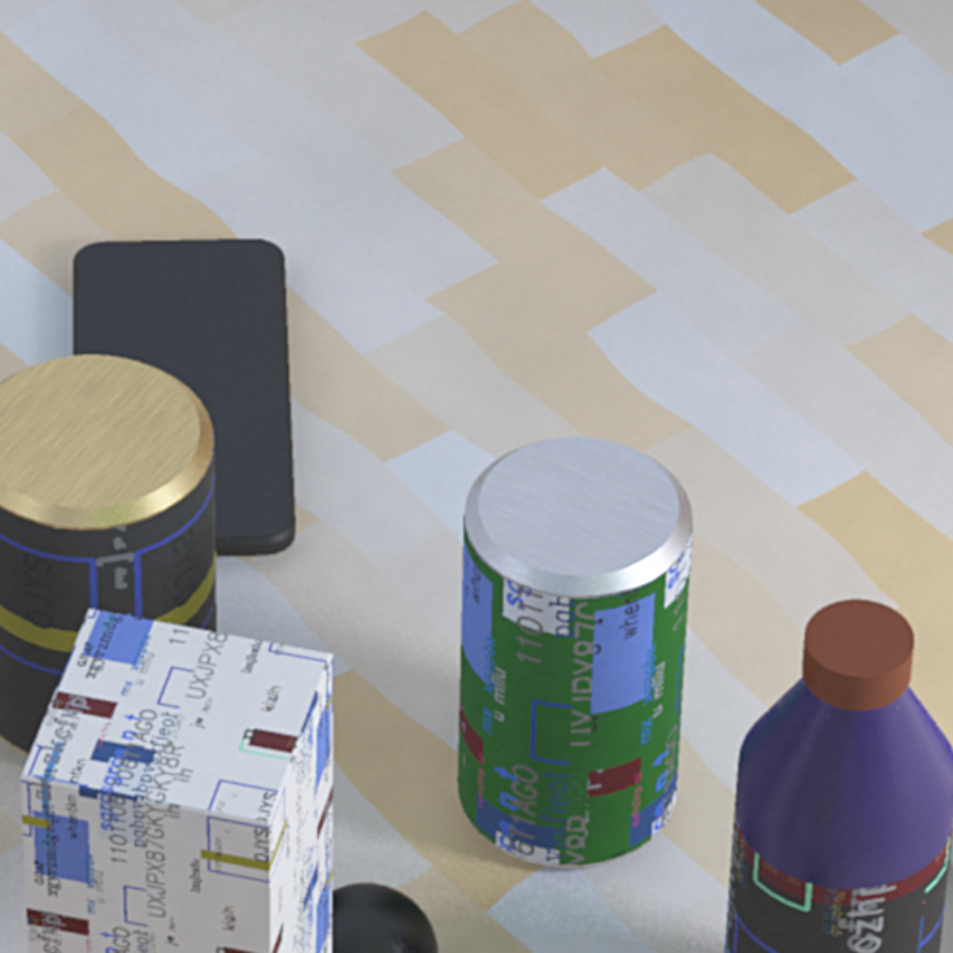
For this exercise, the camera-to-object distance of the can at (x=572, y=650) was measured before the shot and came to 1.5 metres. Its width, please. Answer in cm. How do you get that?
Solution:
Distance from the camera = 150.0 cm (from the question)
Opposite edges: (461, 649), (684, 655)
Size in the image = √((684 − 461)² + (655 − 649)²) = 223 px
Focal length ≈ 6320 px
Real size = distance from the camera × size in the image ÷ focal length = 150.0 × 223 ÷ 6320 = 5.3 cm
